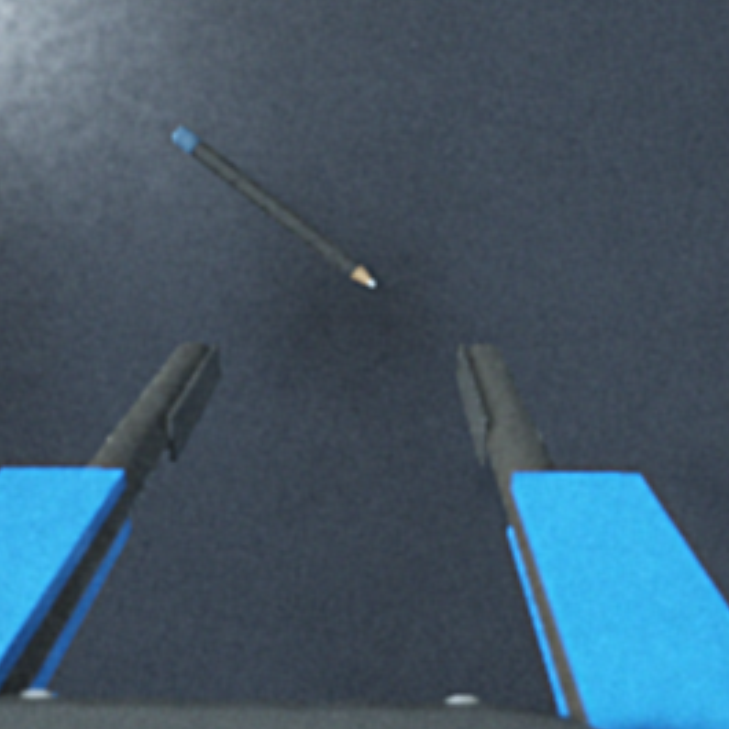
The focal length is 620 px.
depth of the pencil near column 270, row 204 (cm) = 22.4
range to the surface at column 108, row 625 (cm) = 26.7
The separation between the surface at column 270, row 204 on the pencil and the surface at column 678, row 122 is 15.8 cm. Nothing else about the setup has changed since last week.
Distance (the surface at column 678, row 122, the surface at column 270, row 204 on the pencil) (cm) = 15.8
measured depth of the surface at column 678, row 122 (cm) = 22.4
